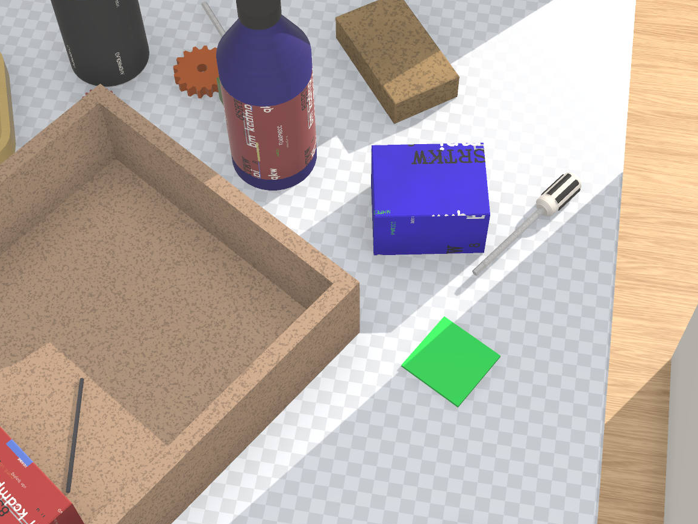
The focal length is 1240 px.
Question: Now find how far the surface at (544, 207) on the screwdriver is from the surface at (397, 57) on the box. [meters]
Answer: 0.176

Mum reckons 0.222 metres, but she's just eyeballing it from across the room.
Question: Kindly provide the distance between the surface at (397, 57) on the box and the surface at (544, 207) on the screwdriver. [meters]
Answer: 0.176

